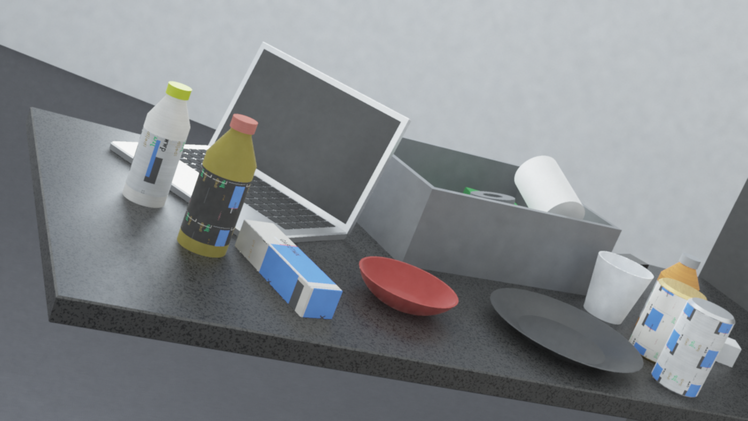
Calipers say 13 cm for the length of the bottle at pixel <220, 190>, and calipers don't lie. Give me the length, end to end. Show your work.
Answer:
Actual size = 13.0 cm (given)
Answer: 13.0 cm
